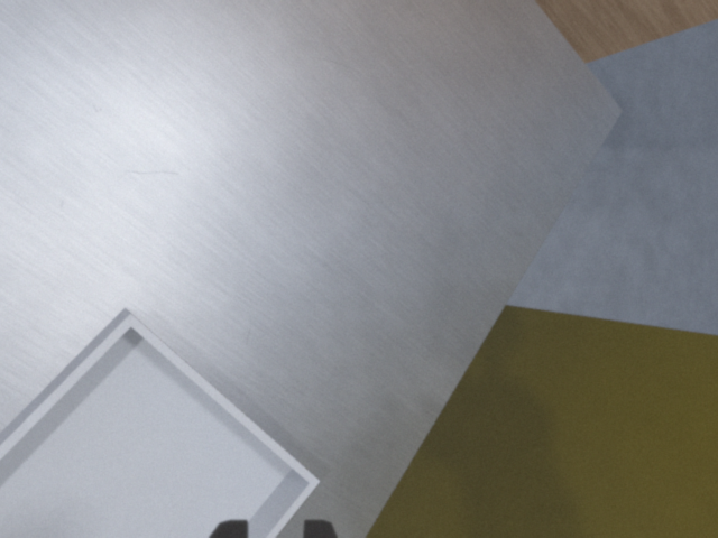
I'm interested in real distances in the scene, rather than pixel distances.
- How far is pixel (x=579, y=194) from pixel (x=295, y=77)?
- approx. 1107 mm
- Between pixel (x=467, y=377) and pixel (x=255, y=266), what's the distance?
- approx. 711 mm
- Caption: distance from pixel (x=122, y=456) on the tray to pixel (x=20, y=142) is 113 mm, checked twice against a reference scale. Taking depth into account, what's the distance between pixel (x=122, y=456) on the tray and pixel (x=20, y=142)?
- 113 mm
